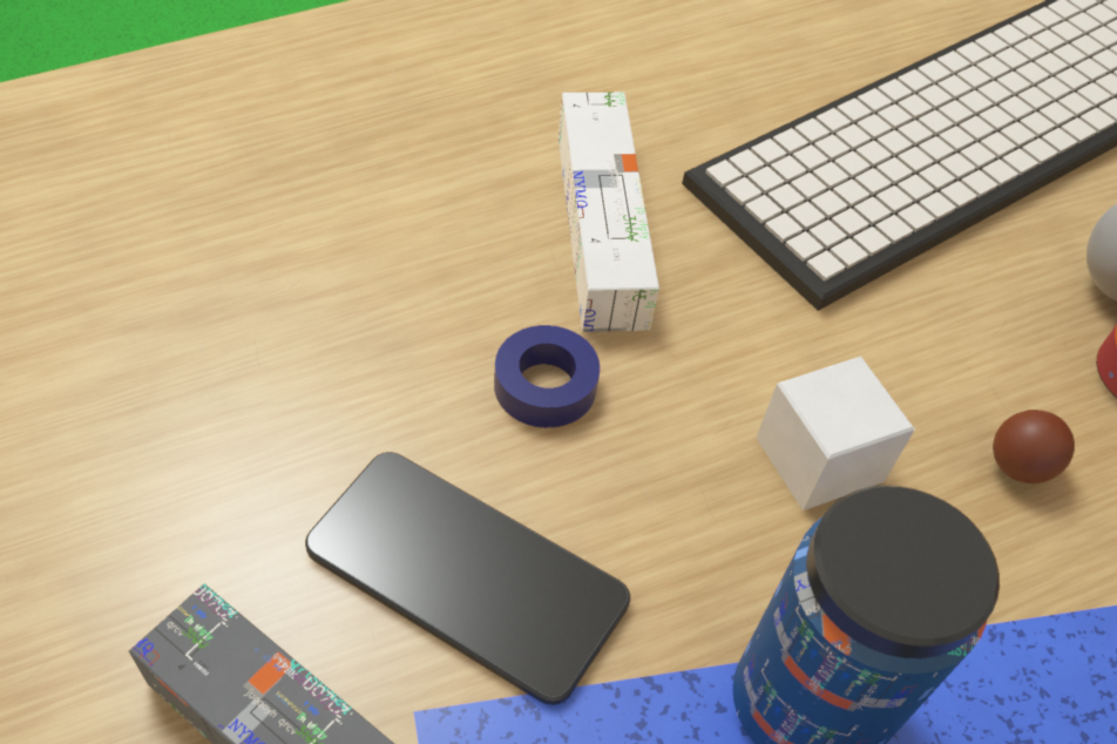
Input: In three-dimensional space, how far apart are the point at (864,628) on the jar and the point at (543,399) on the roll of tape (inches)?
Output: 9.9 in
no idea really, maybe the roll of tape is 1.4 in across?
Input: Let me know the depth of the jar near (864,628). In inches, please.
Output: 16.3 in
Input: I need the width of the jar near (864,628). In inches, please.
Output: 2.9 in
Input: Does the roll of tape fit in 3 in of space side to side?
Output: yes
